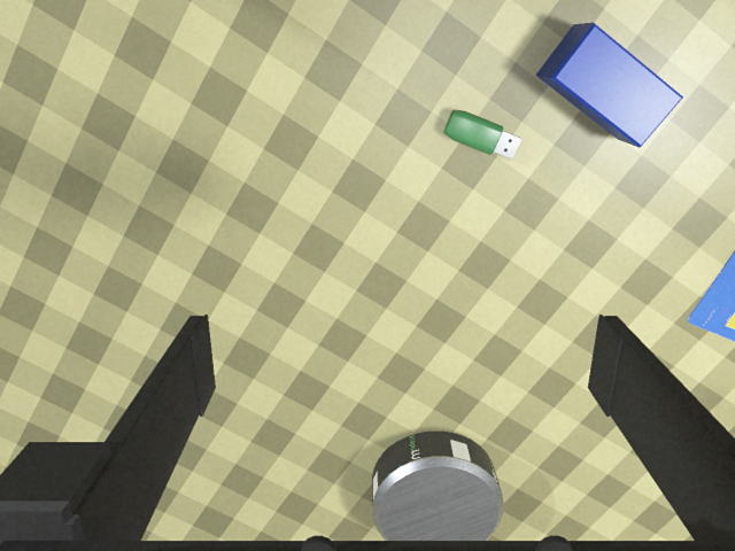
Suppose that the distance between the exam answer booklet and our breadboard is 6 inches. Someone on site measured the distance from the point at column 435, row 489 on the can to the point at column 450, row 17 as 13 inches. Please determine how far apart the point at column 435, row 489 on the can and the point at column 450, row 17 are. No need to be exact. 13 inches
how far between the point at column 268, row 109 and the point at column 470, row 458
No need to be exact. ~11 inches
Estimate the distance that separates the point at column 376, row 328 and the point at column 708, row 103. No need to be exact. ~11 inches
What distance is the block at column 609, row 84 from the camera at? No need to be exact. ~13 inches
